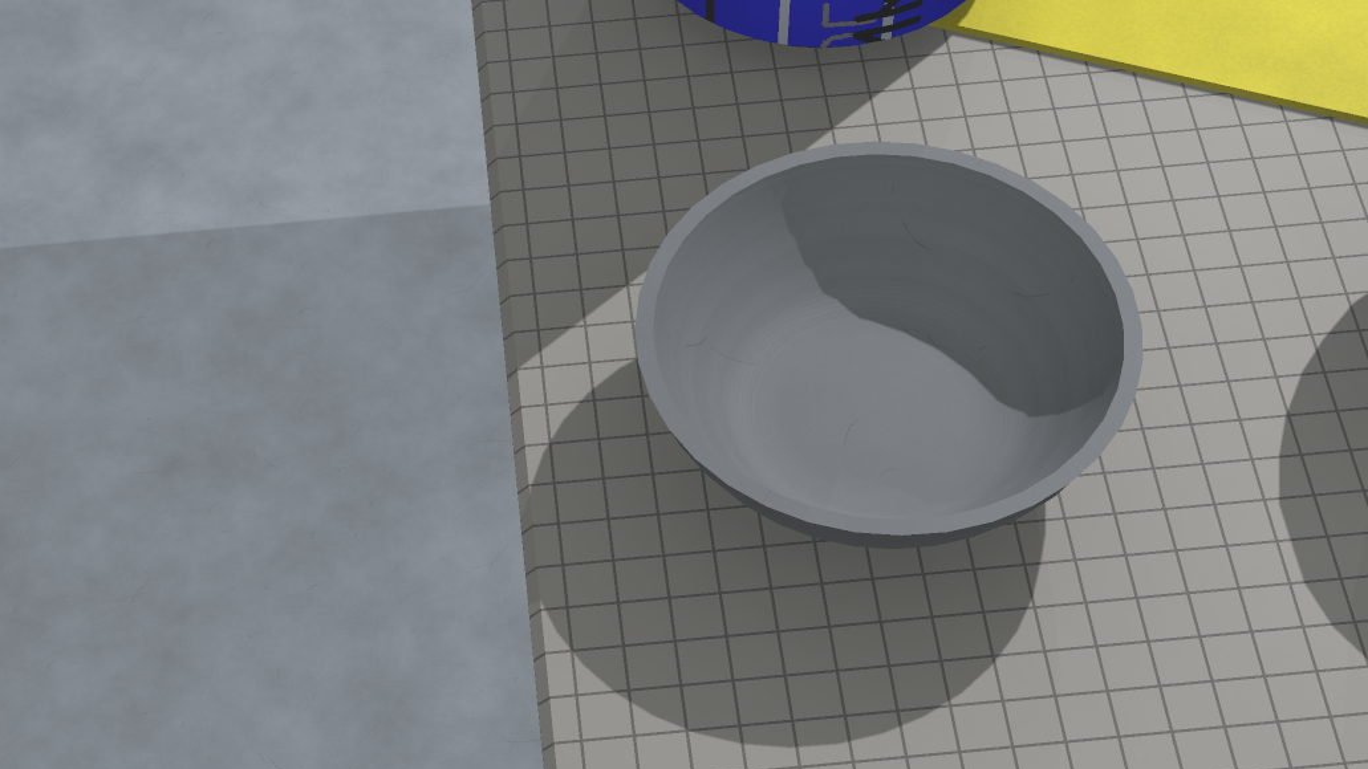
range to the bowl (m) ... 0.414
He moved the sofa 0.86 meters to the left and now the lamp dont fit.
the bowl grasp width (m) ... 0.082
